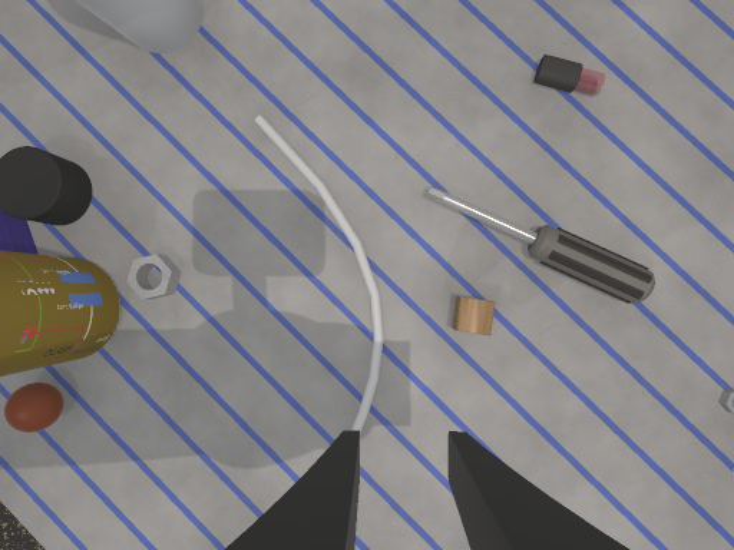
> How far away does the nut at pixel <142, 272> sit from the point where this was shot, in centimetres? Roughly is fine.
29cm
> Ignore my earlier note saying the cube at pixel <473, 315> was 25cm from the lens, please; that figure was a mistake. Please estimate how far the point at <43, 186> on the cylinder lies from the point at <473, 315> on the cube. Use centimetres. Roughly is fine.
27cm
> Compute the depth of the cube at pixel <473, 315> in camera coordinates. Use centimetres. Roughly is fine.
26cm
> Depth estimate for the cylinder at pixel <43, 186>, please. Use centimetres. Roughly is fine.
27cm
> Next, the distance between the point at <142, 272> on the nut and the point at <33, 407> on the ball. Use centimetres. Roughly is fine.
10cm
